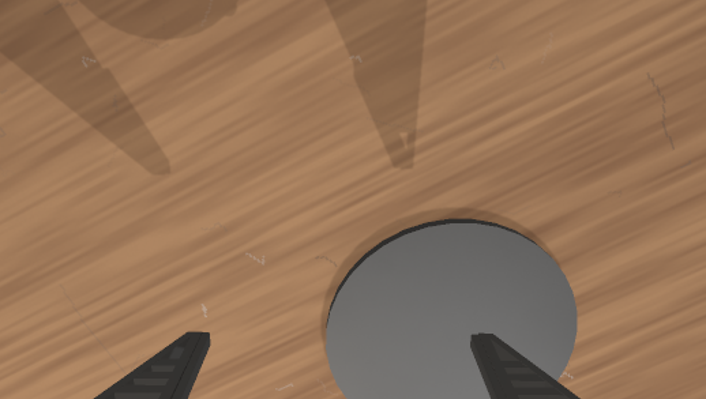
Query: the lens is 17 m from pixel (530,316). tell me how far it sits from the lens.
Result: 17 m can't be right. It looks like about 17.4 cm.
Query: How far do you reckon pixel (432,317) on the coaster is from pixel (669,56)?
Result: 11.4 cm
